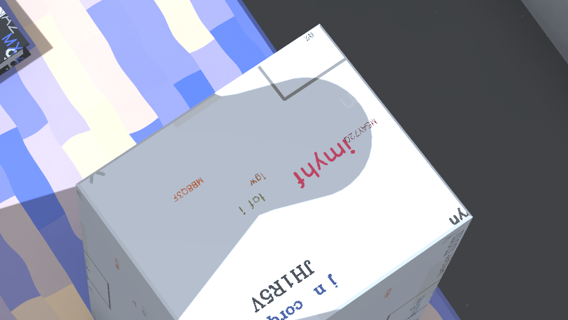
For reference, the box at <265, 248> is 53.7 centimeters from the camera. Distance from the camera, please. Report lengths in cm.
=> 53.7
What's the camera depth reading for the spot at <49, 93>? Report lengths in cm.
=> 70.5
